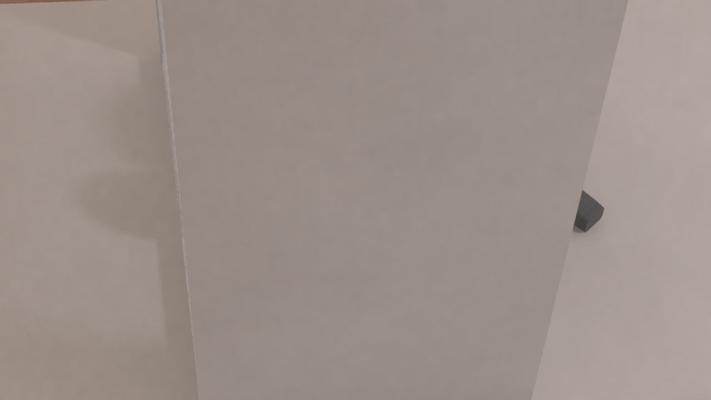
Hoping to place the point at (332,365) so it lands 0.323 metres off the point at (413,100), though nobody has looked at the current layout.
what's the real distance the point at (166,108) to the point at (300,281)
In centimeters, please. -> around 28.6 centimetres
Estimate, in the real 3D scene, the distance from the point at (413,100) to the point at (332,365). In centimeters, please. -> around 23.5 centimetres
